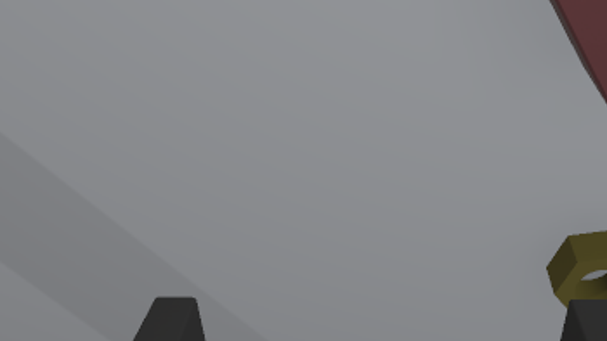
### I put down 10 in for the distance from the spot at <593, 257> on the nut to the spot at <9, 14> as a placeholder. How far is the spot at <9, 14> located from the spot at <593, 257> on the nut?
8.8 in.

